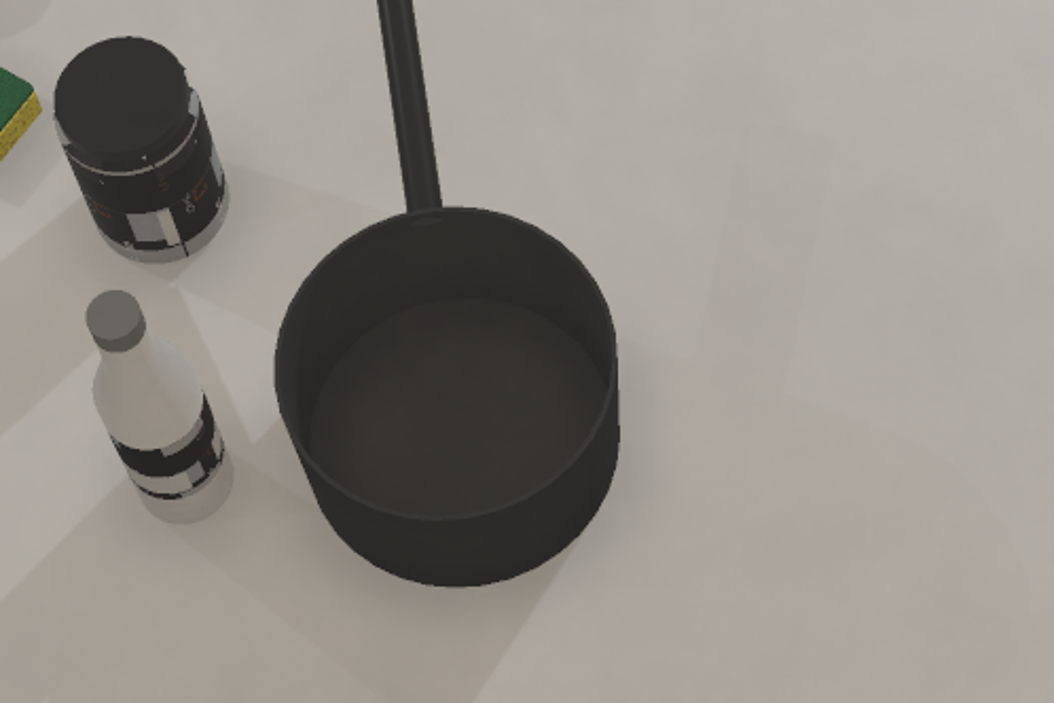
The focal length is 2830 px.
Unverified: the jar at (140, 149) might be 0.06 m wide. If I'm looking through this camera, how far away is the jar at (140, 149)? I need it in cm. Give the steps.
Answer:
Real span ≈ 8.4 cm
Edge pixels: (77, 177), (206, 122)
Span in the image = sqrt((206 - 77)^2 + (177 - 122)^2) = 140 px
Depth = focal length * real span / span in the image = 2830 * 8.4 / 140 = 169.8 cm
